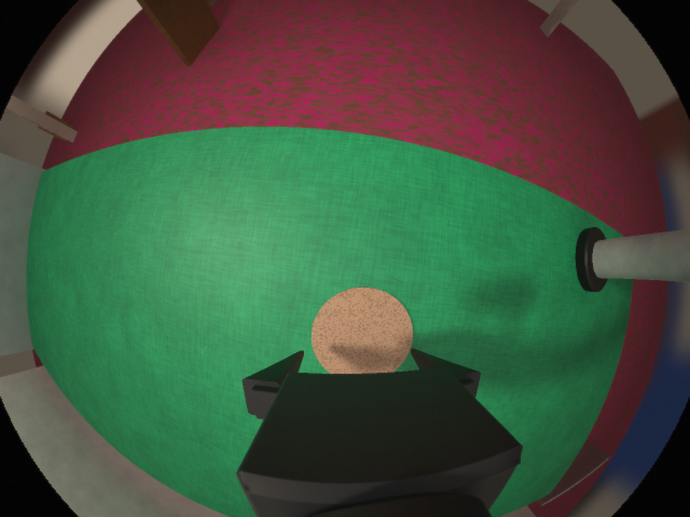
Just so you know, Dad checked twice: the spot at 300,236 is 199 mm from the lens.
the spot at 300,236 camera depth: 199 mm
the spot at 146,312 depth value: 196 mm
